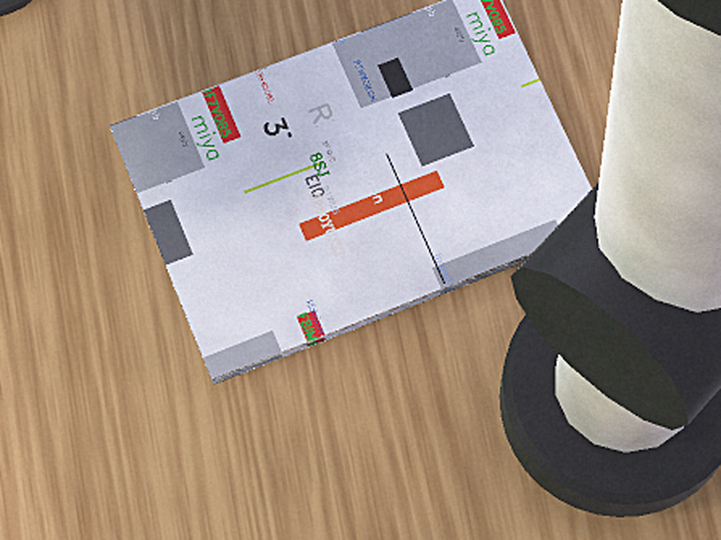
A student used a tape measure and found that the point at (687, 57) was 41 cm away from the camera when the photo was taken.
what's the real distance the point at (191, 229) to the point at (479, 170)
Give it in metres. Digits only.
0.111
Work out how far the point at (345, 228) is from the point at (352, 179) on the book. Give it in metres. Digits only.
0.02
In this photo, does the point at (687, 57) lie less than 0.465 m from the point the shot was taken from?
yes
